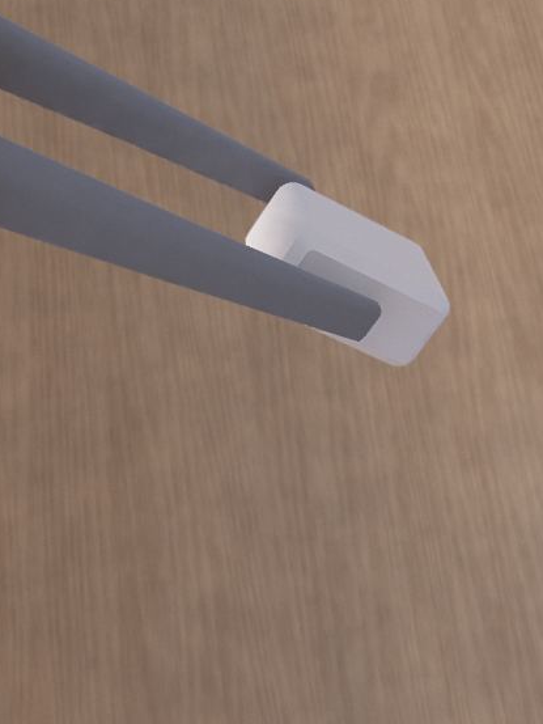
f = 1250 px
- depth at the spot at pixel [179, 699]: 148 cm
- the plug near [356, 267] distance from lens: 28.6 cm
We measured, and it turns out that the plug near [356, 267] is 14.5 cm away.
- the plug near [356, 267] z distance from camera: 14.5 cm
